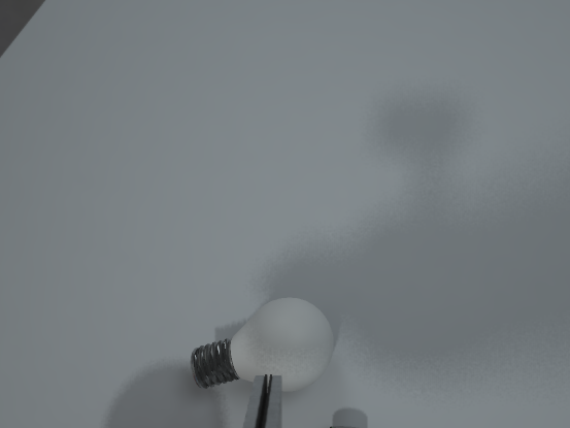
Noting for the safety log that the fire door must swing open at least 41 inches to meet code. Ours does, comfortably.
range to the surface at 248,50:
15.4 inches
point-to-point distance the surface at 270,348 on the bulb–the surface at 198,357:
2 inches
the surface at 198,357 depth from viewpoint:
8.9 inches
